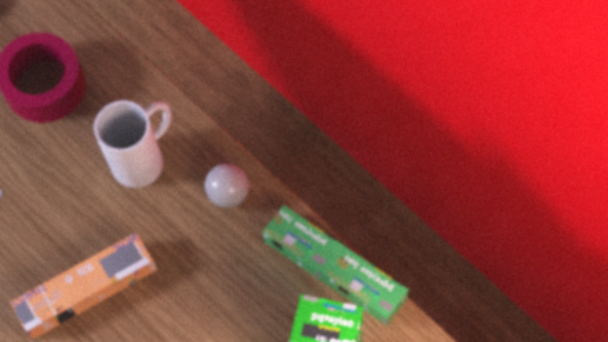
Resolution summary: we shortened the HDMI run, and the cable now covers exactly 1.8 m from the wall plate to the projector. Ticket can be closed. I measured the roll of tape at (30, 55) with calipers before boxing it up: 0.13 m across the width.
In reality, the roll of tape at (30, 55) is 0.13 m wide.
